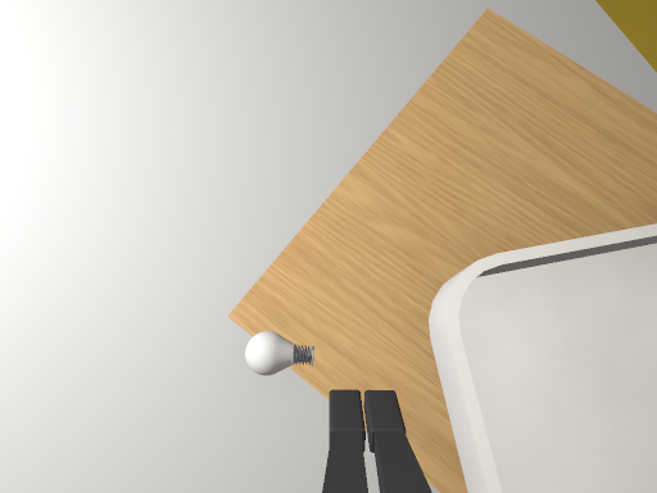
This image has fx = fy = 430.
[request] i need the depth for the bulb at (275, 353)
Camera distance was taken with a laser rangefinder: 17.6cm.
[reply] 17.6cm.
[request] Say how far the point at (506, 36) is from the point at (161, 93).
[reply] About 18.9cm.
